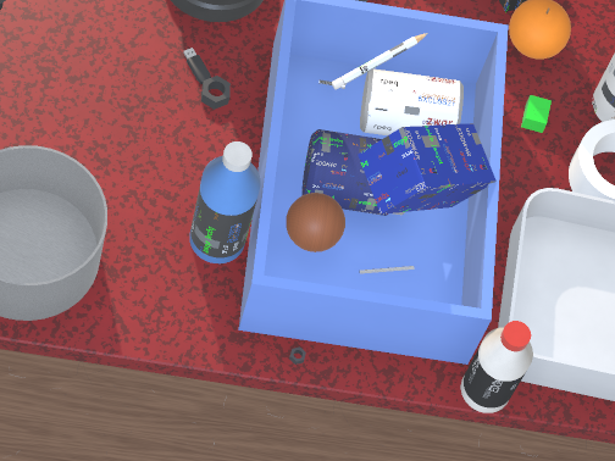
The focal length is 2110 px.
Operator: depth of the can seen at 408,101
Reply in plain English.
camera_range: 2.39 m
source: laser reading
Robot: 2.39 m, as you mentioned.
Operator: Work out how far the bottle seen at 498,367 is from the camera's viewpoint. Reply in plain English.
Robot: That's 2.25 m.
